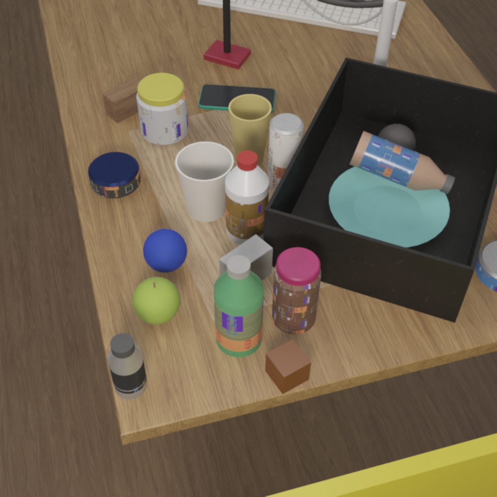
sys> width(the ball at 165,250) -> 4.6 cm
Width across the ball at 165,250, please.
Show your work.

Actual size ≈ 4.6 cm (from the question)
Answer: 4.6 cm
